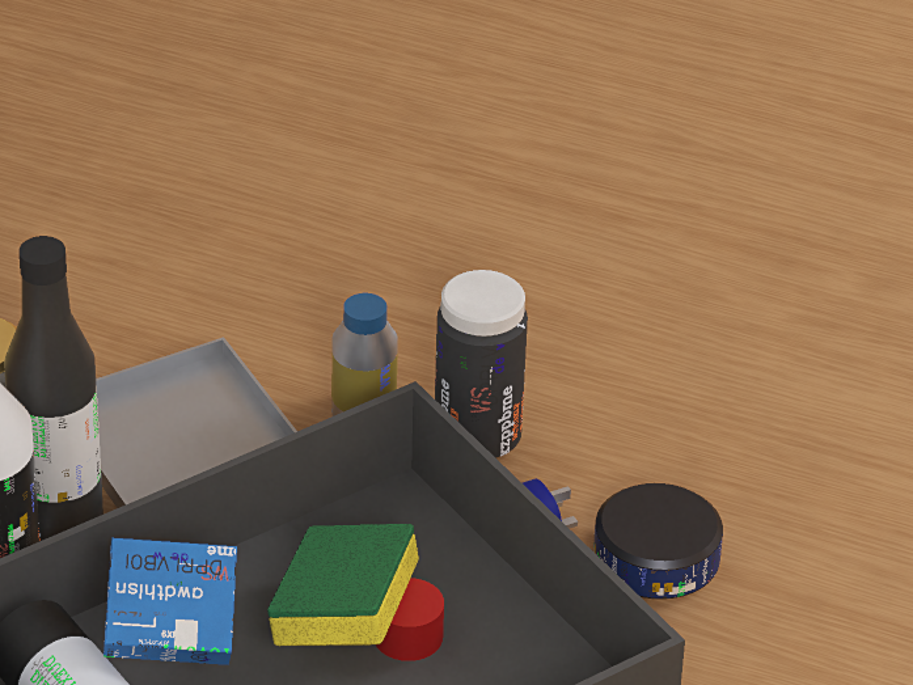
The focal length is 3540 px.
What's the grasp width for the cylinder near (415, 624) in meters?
0.04
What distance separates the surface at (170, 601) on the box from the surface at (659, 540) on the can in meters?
0.34
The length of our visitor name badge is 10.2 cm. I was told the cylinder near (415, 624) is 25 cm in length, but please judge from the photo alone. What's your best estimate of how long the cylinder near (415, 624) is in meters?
0.05
